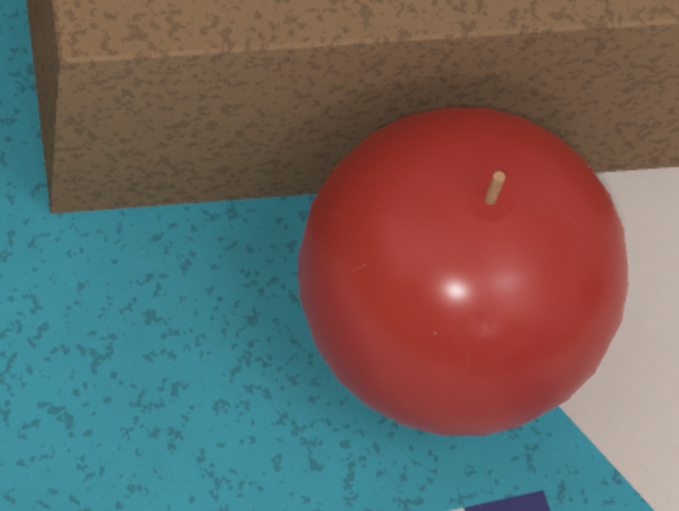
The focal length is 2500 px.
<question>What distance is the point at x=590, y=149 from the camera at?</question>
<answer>Roughly 605mm.</answer>
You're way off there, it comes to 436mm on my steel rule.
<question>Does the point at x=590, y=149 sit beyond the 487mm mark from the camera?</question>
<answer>No</answer>
